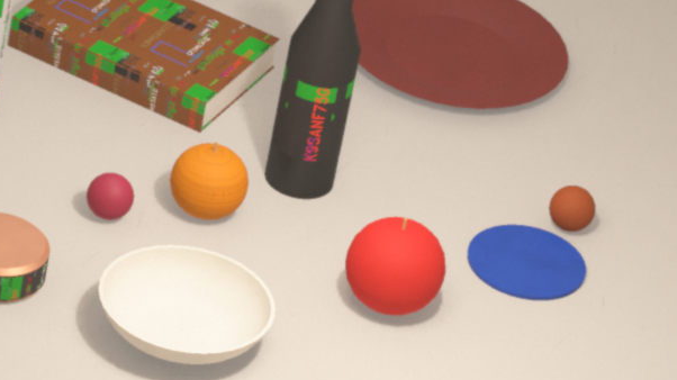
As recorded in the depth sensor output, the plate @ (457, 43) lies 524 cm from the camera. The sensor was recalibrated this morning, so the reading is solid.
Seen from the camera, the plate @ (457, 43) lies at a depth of 524 cm.
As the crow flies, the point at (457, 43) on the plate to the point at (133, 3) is 37 cm.
